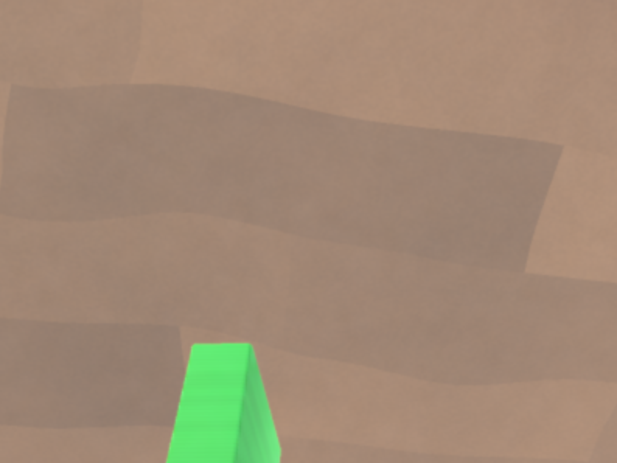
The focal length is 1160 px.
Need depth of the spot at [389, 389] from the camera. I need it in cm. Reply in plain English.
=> Seen from the camera, the spot at [389, 389] lies at a depth of 22.5 cm.
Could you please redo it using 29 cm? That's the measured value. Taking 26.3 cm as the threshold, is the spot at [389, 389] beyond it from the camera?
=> yes
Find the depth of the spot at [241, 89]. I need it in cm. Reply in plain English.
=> The camera is separated from the spot at [241, 89] by 23.5 cm.
